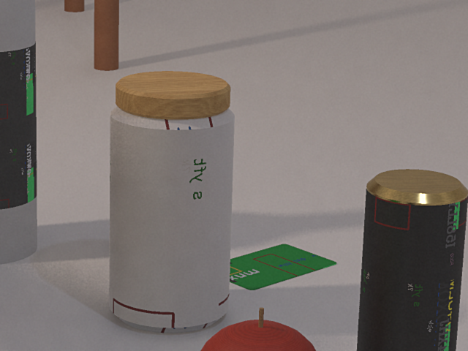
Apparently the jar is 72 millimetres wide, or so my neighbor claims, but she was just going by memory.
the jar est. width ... 75 millimetres
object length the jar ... 163 millimetres
